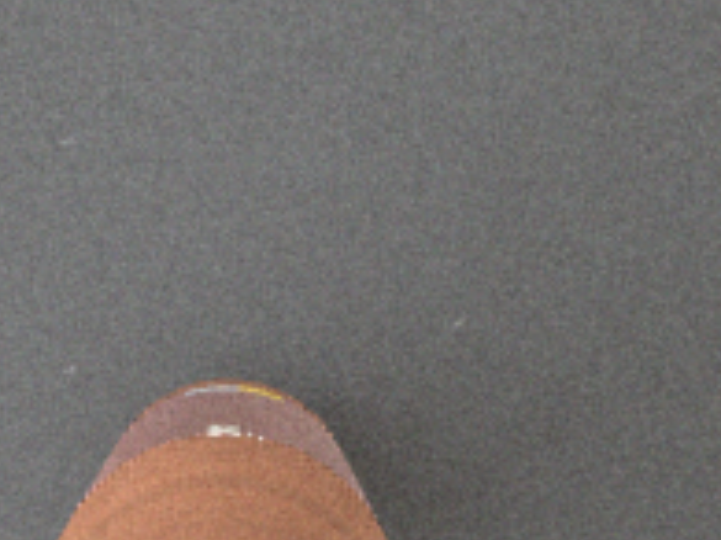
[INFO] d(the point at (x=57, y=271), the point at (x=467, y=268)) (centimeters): 9
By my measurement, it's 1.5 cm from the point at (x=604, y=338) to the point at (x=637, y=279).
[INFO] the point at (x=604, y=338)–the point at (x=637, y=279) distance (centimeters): 1.5
